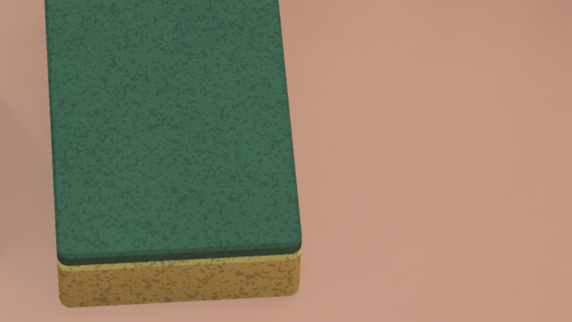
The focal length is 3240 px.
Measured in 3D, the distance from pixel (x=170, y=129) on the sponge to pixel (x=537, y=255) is 12.1 centimeters.
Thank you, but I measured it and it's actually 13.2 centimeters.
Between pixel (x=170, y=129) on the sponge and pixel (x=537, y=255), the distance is 13.2 centimeters.
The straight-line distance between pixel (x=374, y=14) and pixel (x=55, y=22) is 12 centimeters.
